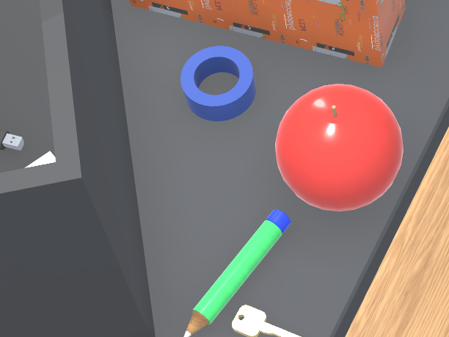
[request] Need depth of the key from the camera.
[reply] 36.9 in
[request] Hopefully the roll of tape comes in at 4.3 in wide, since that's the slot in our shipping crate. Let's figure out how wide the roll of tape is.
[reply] 1.9 in
